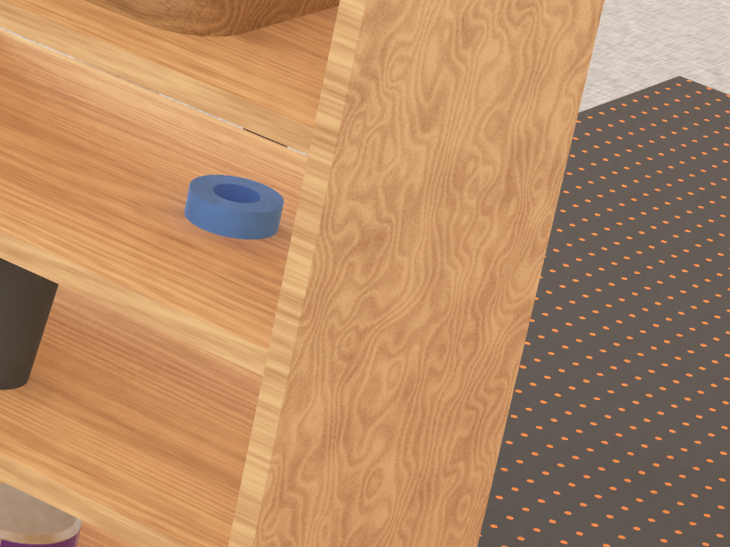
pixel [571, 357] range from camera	3.1 metres
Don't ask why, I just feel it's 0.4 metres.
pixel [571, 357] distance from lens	3.1 metres
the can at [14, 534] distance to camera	2.5 metres
